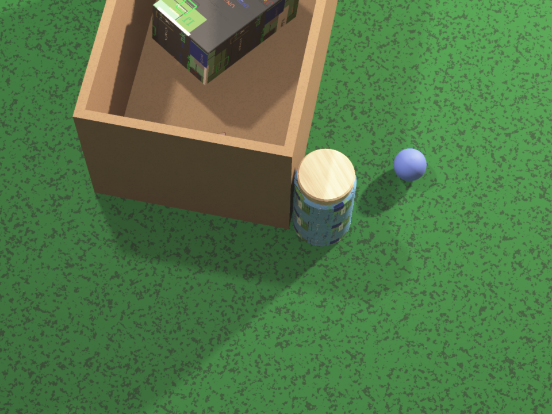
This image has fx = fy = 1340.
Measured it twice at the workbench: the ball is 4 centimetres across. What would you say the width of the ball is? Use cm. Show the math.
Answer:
Real span: about 4.0 cm (your figure)
There's nothing to calculate: the width is 4.0 cm.
